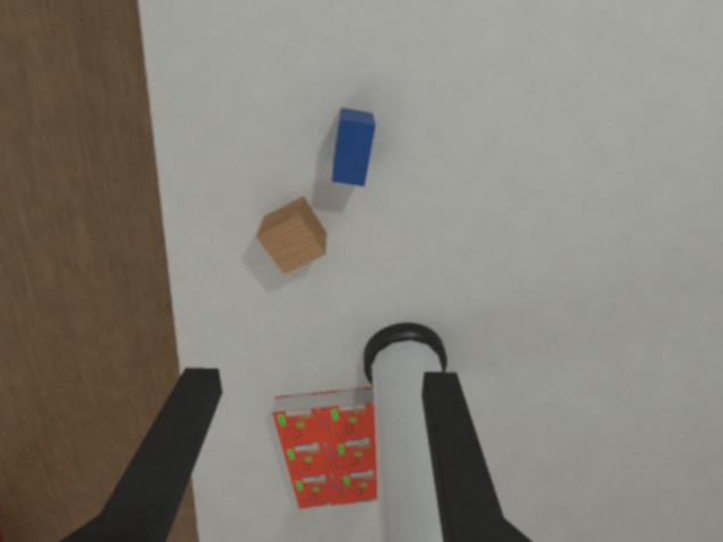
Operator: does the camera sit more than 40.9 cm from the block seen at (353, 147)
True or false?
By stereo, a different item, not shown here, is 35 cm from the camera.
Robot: False.
